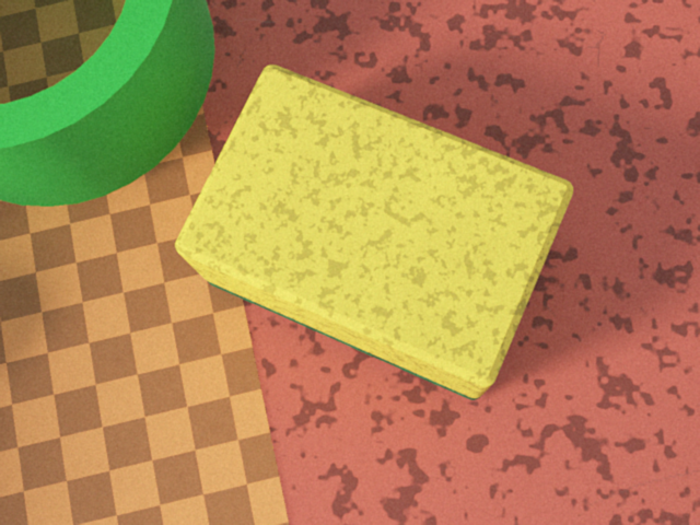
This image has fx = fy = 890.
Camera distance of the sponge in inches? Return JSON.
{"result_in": 8.7}
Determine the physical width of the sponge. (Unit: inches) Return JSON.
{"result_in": 3.4}
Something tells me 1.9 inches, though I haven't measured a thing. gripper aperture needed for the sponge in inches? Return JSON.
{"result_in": 3.4}
